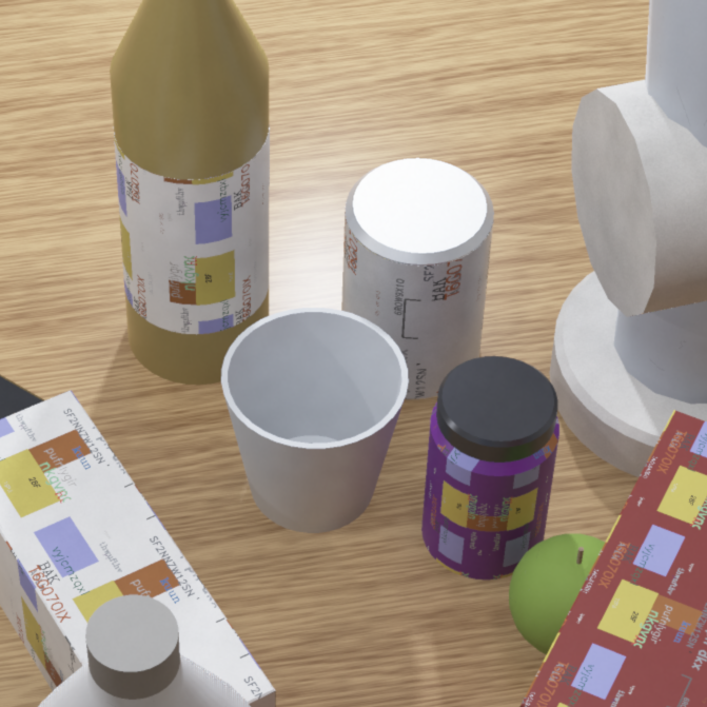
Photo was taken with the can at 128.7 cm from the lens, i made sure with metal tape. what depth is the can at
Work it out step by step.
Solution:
Distance ≈ 128.7 cm, as given
Answer: 128.7 cm
